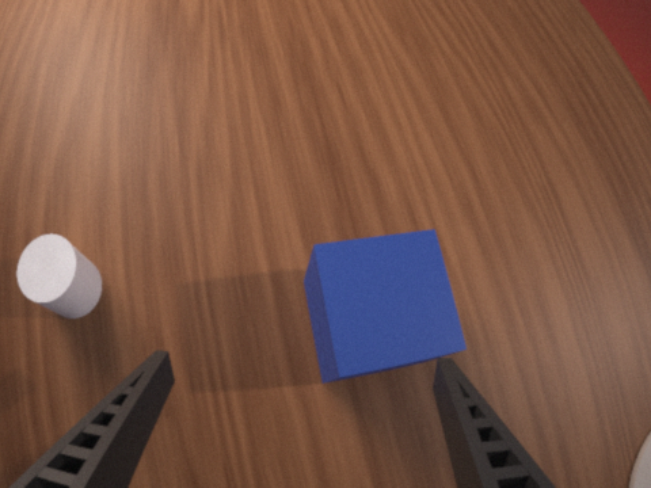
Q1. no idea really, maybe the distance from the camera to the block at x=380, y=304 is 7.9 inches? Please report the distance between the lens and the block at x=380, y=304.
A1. 5.9 inches

